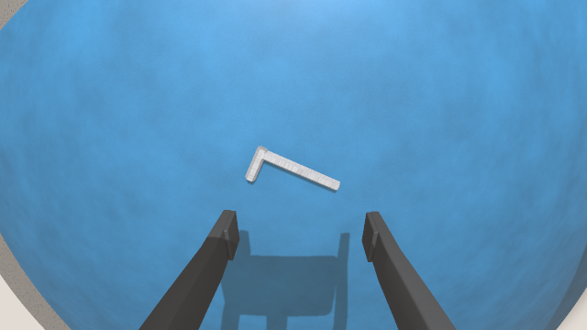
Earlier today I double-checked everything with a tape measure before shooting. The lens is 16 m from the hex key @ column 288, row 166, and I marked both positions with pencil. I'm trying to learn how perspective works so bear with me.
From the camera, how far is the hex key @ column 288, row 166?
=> About 15.6 cm, going by the photo. Is 16 m a typo?
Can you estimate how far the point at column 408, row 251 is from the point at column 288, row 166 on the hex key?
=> Approximately 12.7 cm.
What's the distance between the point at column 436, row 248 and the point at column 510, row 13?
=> ~20.3 cm
